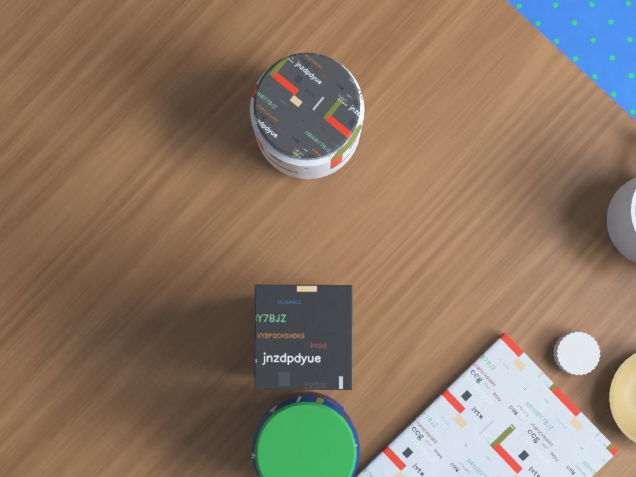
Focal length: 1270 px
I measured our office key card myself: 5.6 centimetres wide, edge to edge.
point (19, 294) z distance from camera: 103.8 centimetres
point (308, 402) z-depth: 93.2 centimetres
